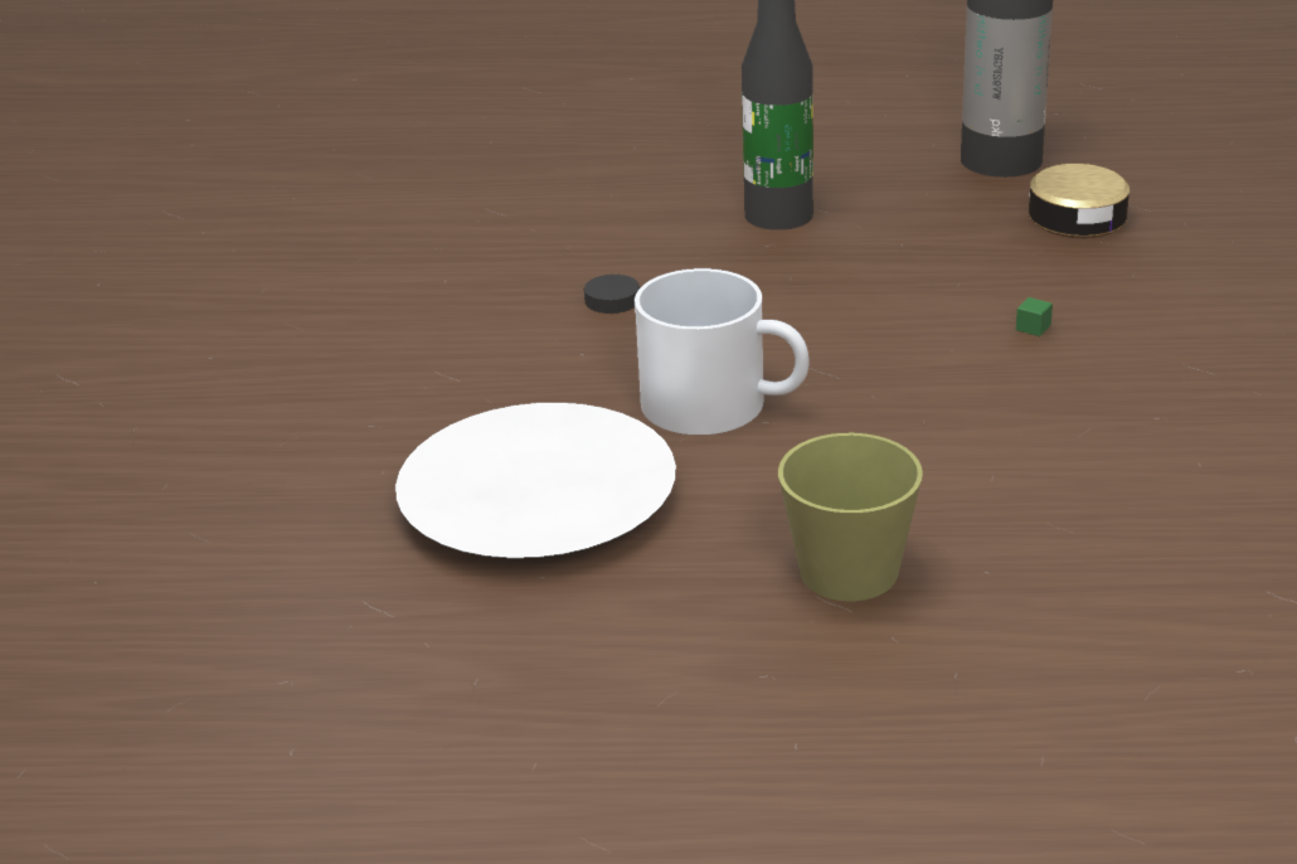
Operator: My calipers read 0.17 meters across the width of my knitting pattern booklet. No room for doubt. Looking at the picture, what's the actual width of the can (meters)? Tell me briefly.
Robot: I'd estimate 0.08 meters.
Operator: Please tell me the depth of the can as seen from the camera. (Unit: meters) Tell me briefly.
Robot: 1.59 meters or so.
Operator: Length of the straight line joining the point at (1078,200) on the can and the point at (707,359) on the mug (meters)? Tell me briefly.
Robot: About 0.43 meters apart.
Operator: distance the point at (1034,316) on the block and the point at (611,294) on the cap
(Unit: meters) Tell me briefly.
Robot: approx 0.33 meters
